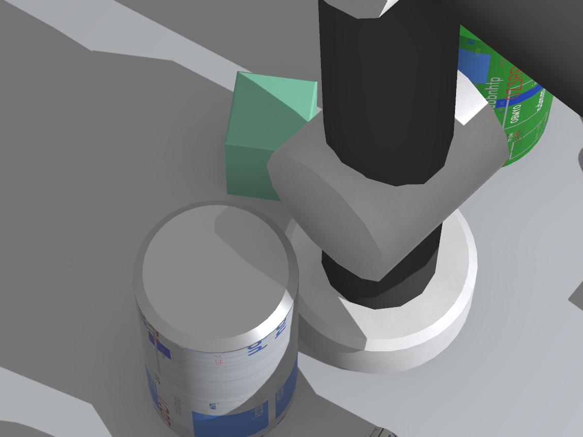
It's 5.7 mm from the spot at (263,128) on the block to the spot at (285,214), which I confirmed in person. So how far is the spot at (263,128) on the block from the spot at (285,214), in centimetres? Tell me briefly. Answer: About 5.7 cm, going by the photo. Is 5.7 mm a typo?
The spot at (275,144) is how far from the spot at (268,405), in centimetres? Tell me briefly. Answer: They're about 11.7 cm apart.
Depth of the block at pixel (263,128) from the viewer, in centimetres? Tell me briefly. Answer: It's 100.7 cm away.
